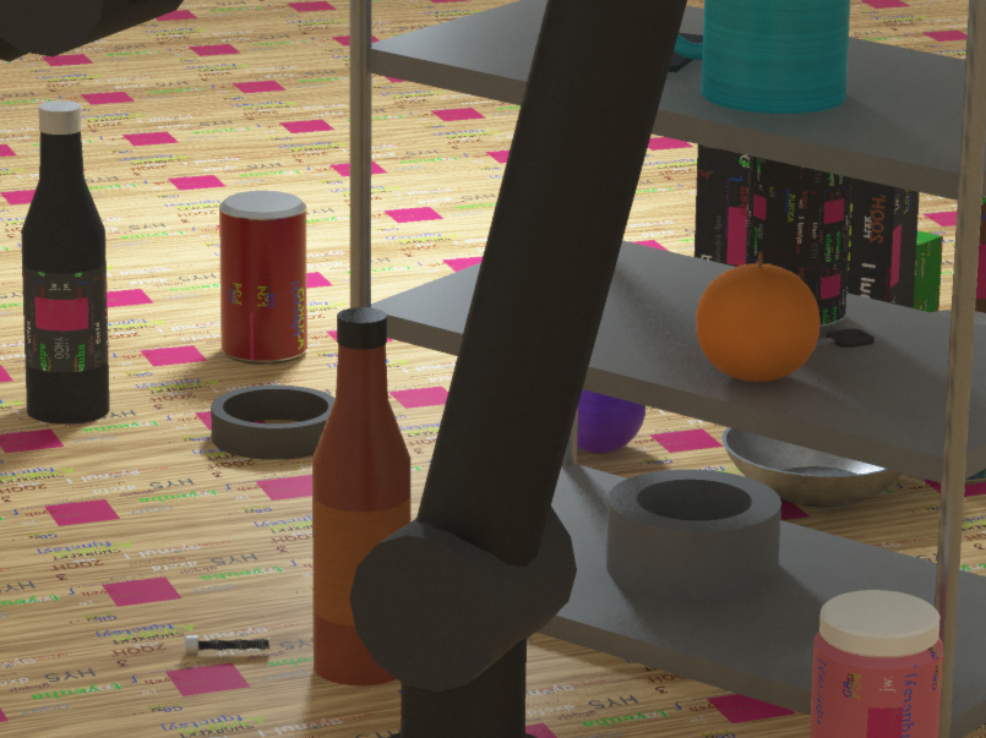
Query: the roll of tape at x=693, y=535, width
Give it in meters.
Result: 0.11 metres
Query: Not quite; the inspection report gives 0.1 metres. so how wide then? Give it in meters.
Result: 0.1 metres
